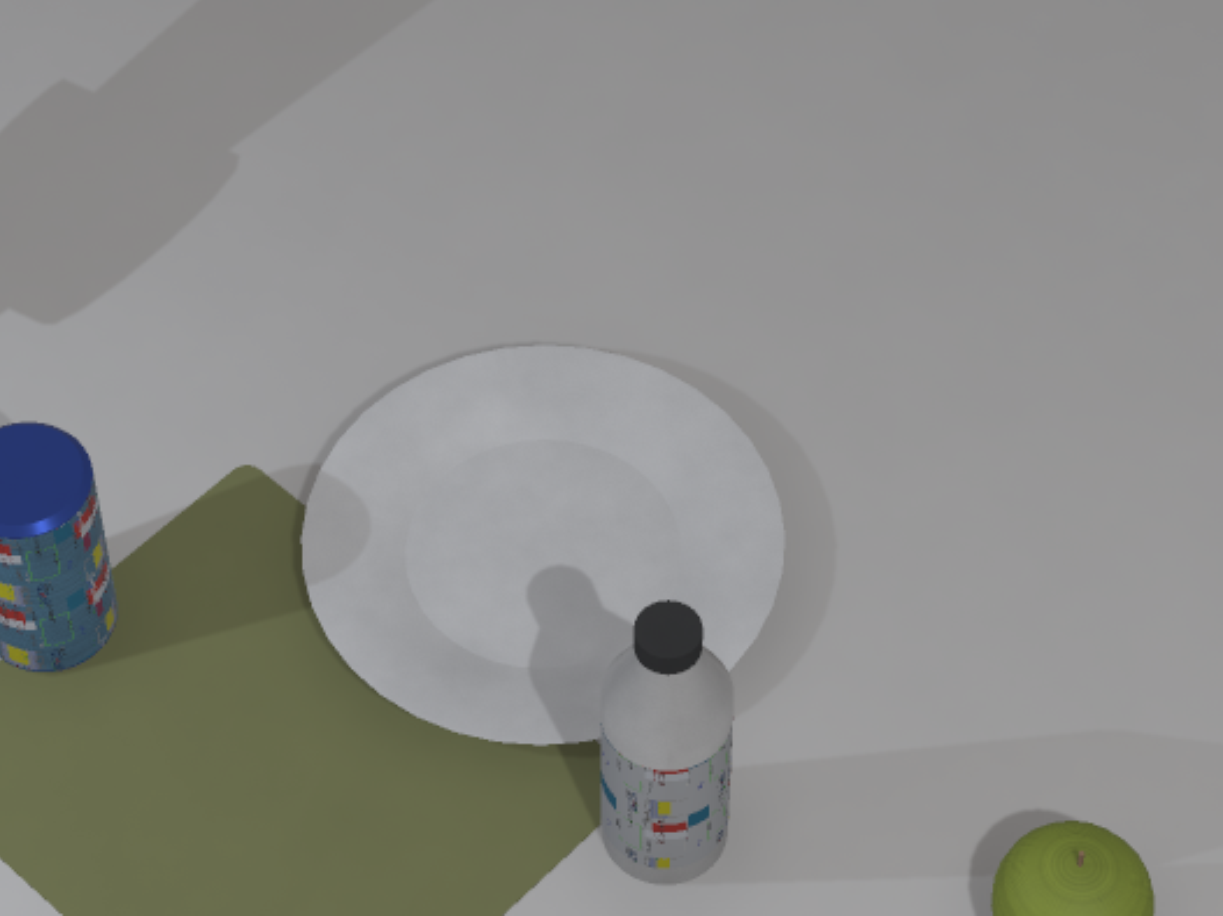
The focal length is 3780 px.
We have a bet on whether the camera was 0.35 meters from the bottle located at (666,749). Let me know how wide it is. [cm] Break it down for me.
Distance from the camera ≈ 167.8 cm
Opposite edges: (601, 742), (731, 742)
Span in pixels = 731 − 601 = 130 px
Real span = distance from the camera × span in pixels / focal length = 167.8 × 130 / 3780 = 5.8 cm
